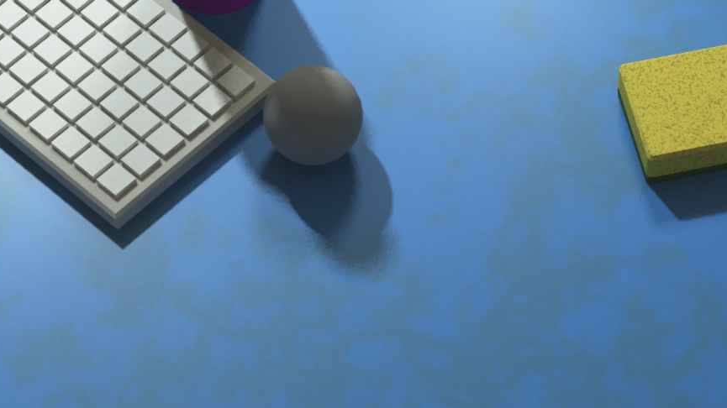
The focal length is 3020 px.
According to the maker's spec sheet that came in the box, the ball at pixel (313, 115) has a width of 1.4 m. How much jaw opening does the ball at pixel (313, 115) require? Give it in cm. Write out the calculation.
1.4 m can't be right, so I'll go by the picture.
Distance from the camera ≈ 170.2 cm
Edge pixels: (263, 115), (362, 115)
Size in pixels = 362 - 263 = 99 px
True size = distance from the camera × size in pixels / focal length = 170.2 × 99 / 3020 = 5.6 cm
